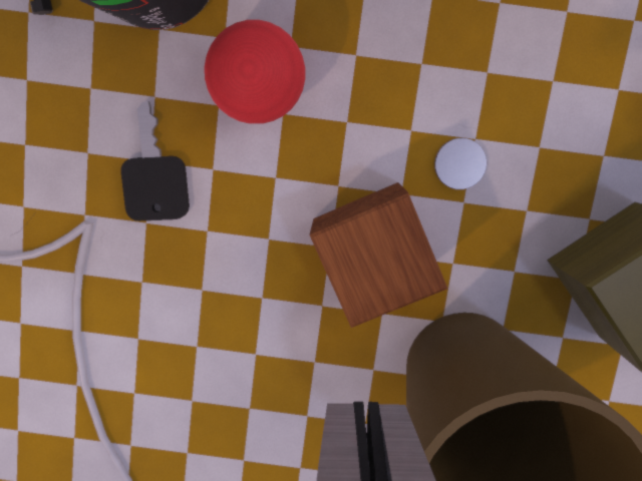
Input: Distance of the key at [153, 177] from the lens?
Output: Roughly 0.26m.
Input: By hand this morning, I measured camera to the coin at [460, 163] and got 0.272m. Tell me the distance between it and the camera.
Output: The stated value is 0.272m.
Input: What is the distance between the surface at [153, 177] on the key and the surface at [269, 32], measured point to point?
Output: Straight line: 0.089m.
